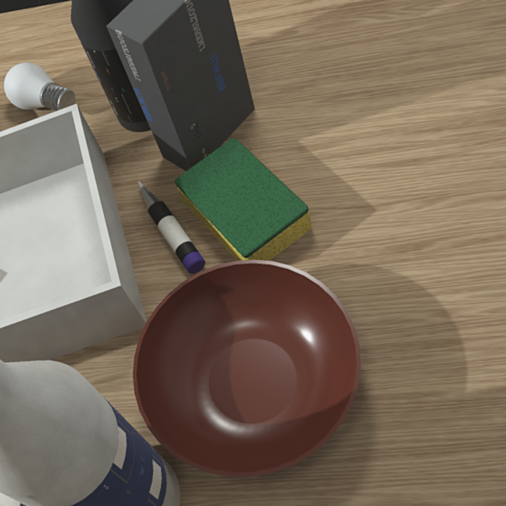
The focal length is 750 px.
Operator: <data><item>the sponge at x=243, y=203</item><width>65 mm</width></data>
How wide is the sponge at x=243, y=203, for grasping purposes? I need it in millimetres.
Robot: 65
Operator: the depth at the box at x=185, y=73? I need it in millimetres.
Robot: 550
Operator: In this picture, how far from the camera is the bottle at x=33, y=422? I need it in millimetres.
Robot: 329
